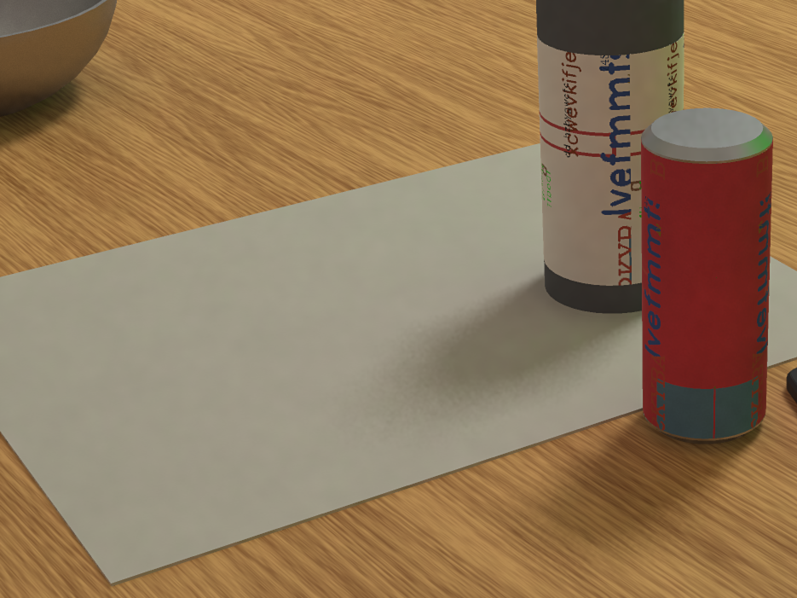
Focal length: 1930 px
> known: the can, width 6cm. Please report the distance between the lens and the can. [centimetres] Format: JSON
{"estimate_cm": 89.7}
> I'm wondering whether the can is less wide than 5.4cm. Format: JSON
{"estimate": false}
